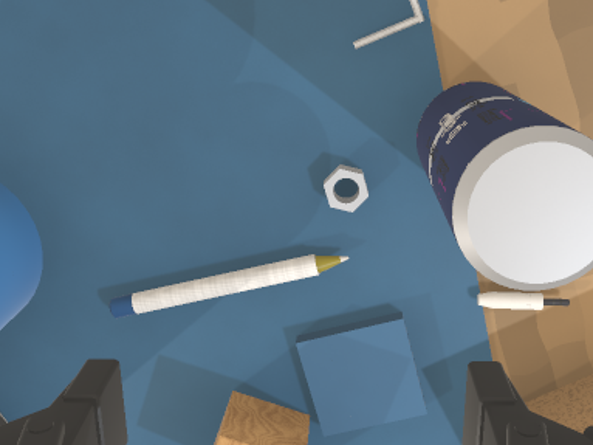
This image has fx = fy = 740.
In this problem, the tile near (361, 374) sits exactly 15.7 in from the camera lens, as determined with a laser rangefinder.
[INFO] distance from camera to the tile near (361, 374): 15.7 in
